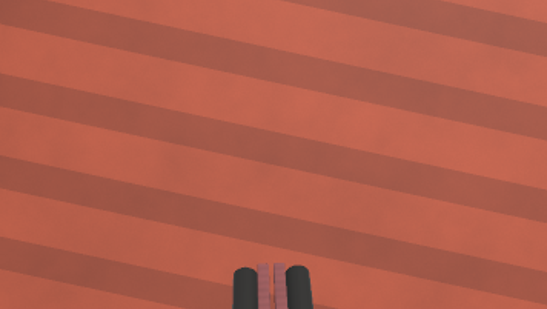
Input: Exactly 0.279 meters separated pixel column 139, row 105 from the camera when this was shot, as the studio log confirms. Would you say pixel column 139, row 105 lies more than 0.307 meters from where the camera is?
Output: No
